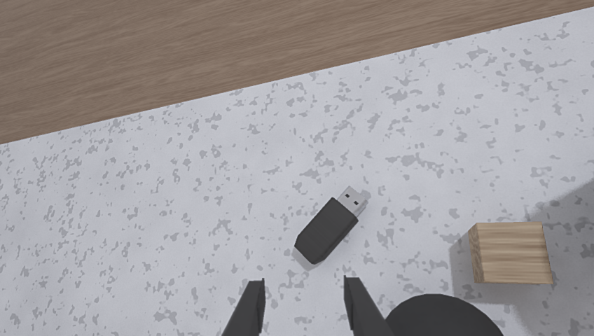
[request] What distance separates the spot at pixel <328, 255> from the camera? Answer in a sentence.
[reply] The depth at the spot at pixel <328, 255> is 8.2 inches.
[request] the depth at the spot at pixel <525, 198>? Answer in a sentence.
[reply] The camera sees the spot at pixel <525, 198> at a depth of 7.4 inches.
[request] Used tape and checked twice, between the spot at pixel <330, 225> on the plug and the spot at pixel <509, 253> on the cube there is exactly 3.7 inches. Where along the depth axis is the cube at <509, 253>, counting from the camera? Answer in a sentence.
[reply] The camera sees the cube at <509, 253> at a depth of 6.6 inches.
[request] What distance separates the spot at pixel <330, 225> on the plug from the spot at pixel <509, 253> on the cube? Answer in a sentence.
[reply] Measured point to point, the spot at pixel <330, 225> on the plug and the spot at pixel <509, 253> on the cube are 3.7 inches apart.
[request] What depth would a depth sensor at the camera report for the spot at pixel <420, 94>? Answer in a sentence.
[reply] Measured from the camera, the spot at pixel <420, 94> is 9.3 inches away.
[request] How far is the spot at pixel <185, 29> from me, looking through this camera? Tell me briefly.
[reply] The depth of the spot at pixel <185, 29> is 54 inches.
